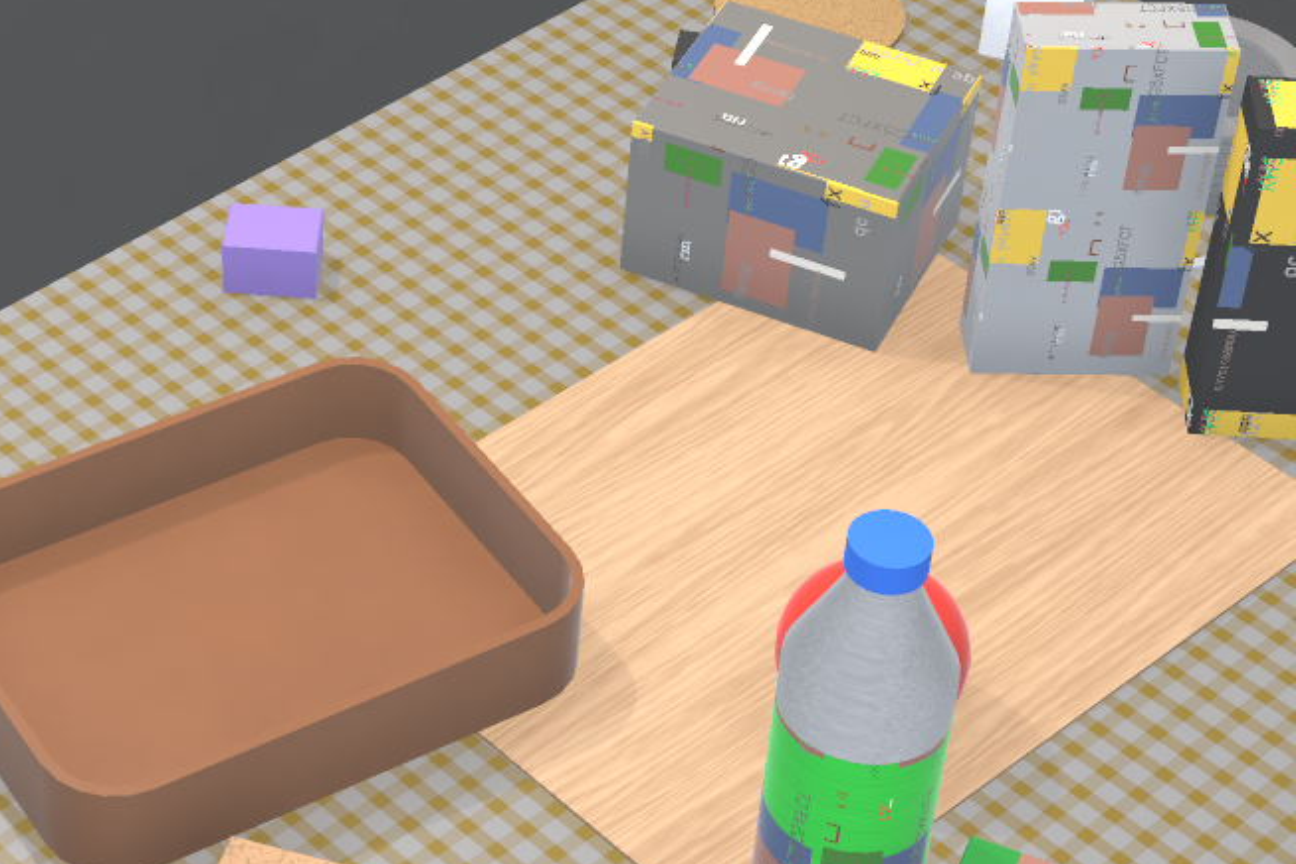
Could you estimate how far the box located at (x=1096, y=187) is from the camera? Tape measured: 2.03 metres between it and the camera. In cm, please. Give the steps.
Distance = 203.0 cm (from the question)
No estimate is needed, so the answer is 203.0 cm.
